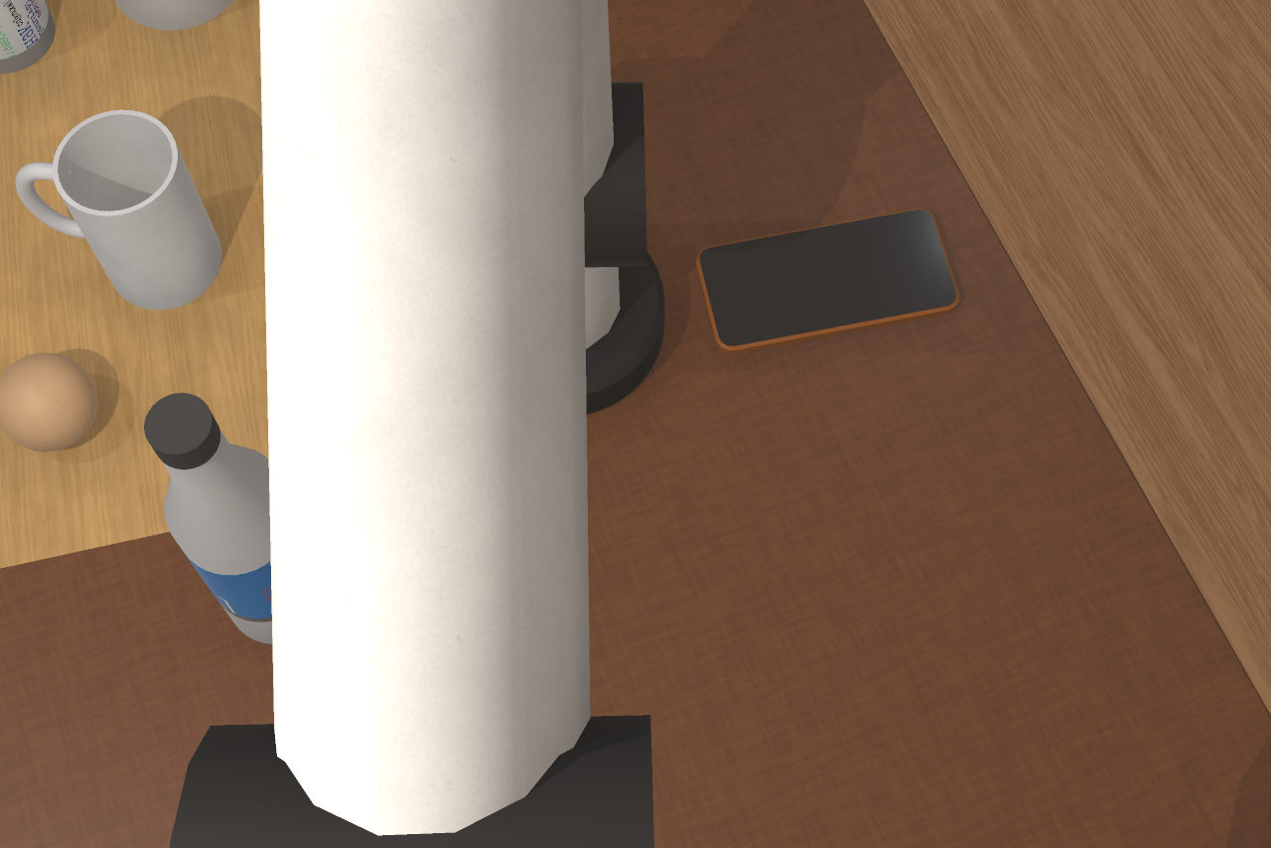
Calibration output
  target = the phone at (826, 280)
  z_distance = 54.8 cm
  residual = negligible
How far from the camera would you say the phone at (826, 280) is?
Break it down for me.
Distance from the camera ≈ 54.8 cm (as stated)
There's nothing to calculate: the depth is 54.8 cm.
